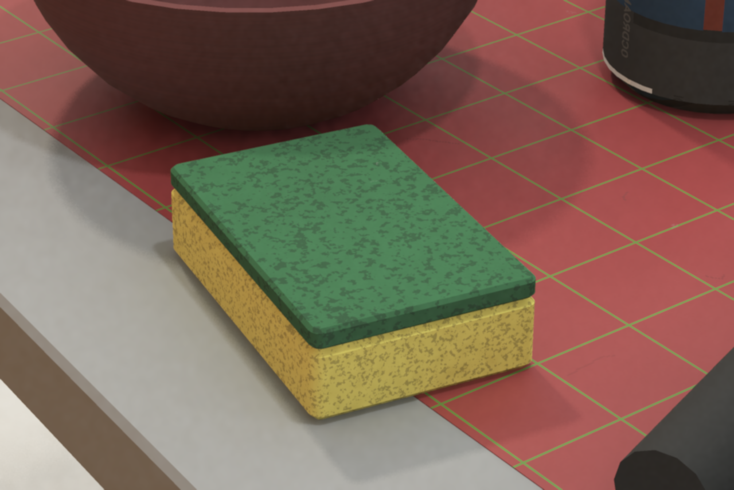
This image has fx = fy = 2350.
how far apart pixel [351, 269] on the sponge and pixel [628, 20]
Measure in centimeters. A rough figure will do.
18 centimetres

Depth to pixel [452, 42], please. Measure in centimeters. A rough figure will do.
79 centimetres

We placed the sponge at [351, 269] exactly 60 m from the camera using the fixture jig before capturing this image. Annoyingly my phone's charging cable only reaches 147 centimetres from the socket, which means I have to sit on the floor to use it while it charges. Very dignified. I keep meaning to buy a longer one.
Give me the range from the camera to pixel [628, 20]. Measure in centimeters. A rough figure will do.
74 centimetres

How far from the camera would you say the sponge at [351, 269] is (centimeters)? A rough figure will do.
Roughly 60 centimetres. The 60 m figure must have the wrong number or unit.

